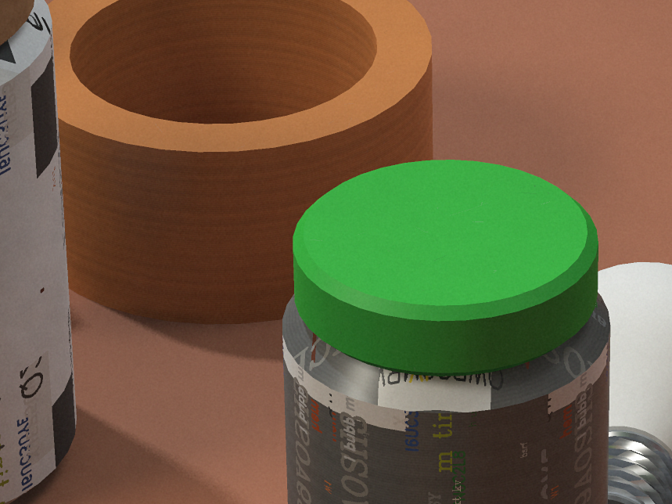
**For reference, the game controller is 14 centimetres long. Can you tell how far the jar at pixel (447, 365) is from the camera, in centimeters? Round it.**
about 75 centimetres

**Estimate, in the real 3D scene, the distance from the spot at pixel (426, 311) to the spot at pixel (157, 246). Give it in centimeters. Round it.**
about 27 centimetres

